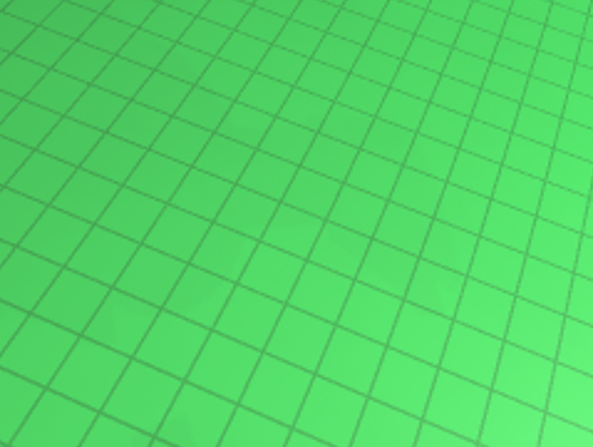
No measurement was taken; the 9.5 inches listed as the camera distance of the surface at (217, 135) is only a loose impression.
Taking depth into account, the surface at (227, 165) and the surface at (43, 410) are 4.5 inches apart.
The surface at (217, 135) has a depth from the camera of 9.9 inches.
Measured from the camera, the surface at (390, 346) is 8.1 inches away.
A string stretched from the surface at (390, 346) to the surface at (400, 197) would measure 2.6 inches.
